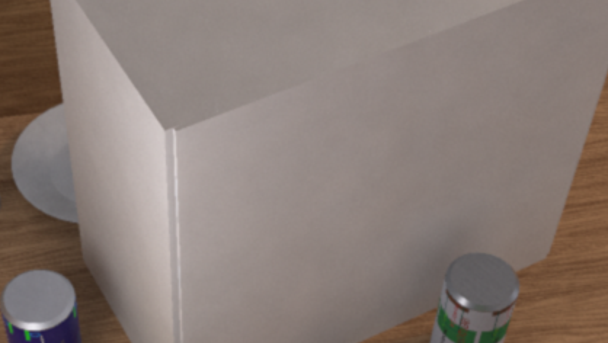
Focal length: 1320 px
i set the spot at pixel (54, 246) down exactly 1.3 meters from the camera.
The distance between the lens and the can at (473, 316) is 1.14 meters.
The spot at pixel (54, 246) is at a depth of 1.3 meters.
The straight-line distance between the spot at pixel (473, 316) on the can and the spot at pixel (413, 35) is 0.29 meters.
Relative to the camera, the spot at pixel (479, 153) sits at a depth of 1.12 meters.
